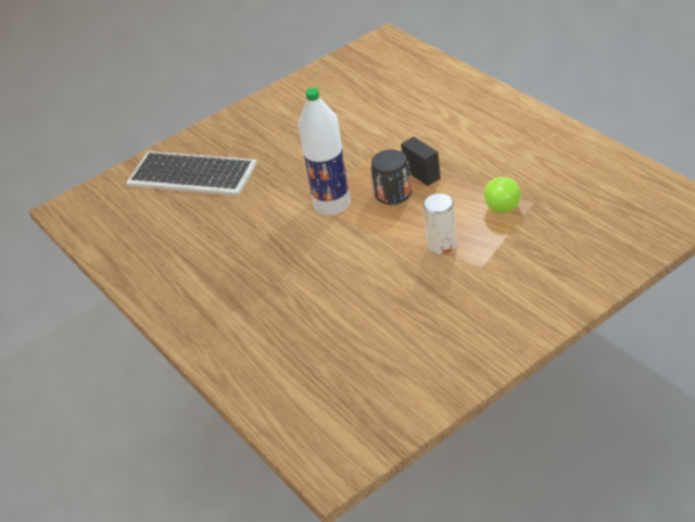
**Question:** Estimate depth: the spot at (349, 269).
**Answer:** 2.37 metres

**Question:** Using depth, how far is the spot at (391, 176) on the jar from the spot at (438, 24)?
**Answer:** 2.01 metres

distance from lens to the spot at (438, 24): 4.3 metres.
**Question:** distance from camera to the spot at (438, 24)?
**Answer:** 4.3 metres

